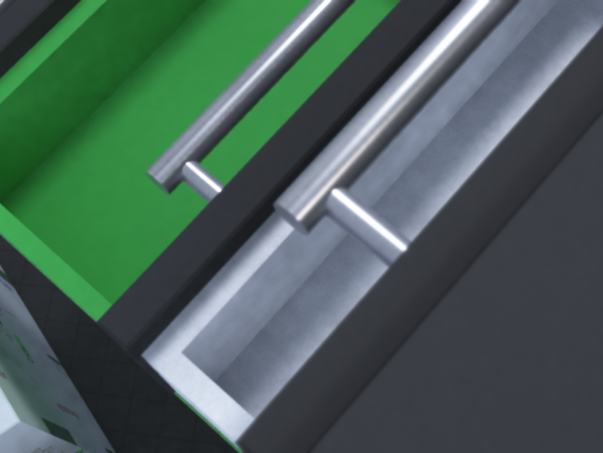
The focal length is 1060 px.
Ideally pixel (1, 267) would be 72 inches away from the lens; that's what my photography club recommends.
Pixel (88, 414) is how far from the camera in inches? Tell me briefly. Somewhere near 24.7 inches.
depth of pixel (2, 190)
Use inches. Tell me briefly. 18.8 inches, roughly.
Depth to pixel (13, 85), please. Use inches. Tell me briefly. Looks like 16.9 inches.
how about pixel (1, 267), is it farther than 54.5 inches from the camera no
